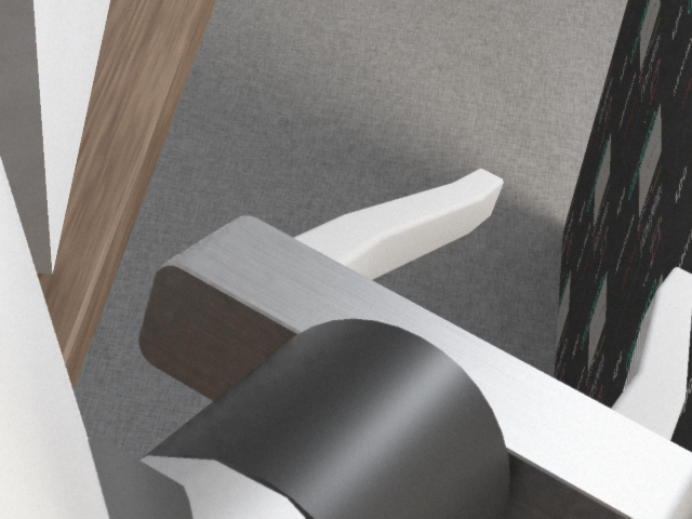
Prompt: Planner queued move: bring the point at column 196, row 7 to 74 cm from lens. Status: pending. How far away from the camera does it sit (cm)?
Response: 76

